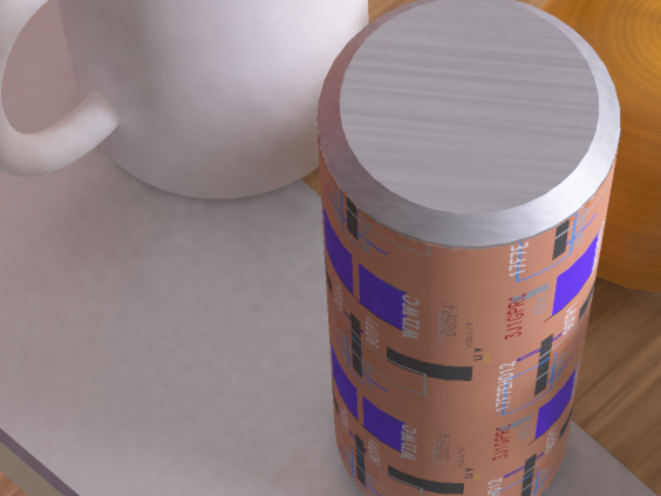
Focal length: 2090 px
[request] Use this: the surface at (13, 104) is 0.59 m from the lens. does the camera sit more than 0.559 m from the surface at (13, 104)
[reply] Yes
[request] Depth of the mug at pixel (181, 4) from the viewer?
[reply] Around 0.495 m
